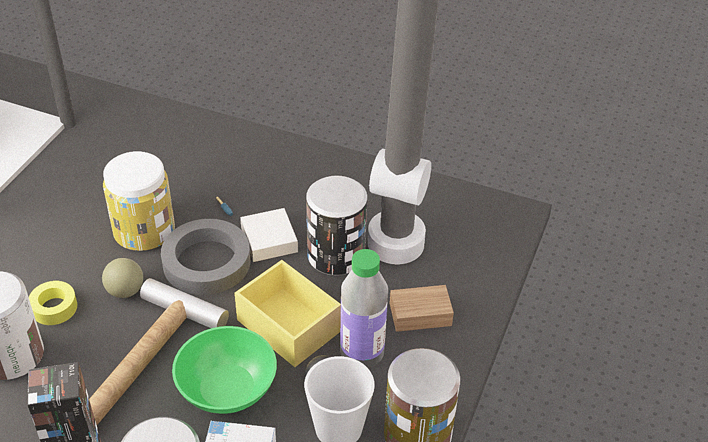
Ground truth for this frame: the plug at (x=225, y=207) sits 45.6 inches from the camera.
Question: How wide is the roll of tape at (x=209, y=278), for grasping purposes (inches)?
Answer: ~3.7 inches.

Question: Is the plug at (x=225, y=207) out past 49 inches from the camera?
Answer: No.

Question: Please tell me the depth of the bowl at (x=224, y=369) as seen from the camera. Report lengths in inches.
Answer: ~39.2 inches.

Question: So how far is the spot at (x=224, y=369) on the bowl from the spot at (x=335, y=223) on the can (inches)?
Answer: ~7.3 inches.

